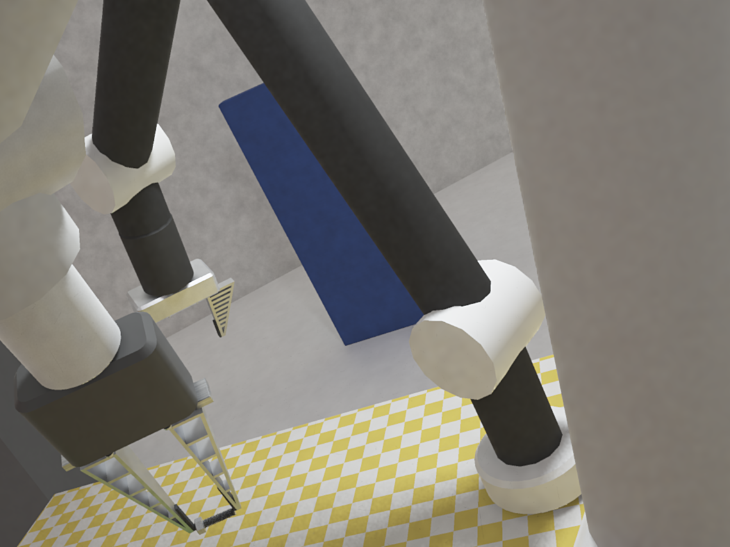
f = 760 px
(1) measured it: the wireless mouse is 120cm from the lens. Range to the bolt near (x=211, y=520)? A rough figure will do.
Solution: 50cm
